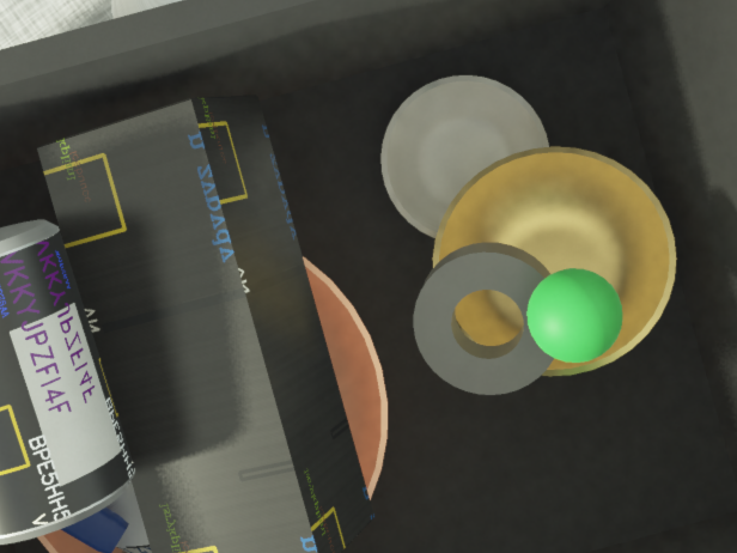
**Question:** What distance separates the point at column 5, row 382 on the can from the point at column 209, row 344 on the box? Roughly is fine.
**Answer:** 8 centimetres

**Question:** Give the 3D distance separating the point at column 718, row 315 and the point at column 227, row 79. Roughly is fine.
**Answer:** 26 centimetres

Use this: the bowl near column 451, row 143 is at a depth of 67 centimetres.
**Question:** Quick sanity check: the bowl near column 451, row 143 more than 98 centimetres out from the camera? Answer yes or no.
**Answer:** No

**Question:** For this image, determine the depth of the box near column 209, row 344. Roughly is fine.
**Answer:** 50 centimetres

